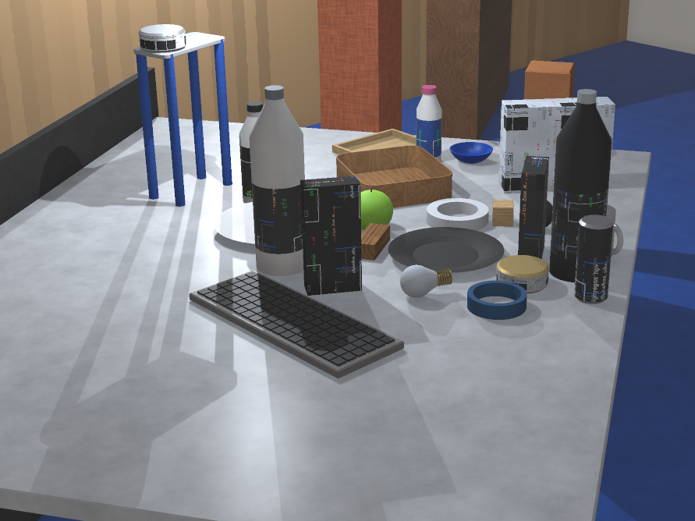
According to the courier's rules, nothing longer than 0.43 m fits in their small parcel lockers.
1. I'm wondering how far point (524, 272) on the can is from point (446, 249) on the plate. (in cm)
21
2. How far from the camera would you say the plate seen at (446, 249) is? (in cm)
209
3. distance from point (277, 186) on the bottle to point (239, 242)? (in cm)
23
